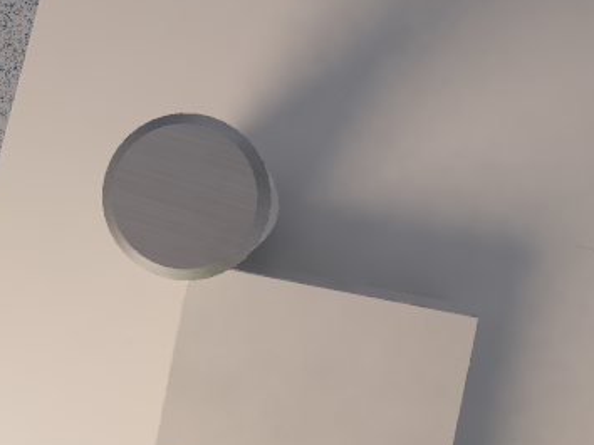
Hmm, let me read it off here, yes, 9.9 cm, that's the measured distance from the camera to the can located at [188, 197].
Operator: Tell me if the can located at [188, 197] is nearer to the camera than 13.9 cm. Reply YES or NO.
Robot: YES
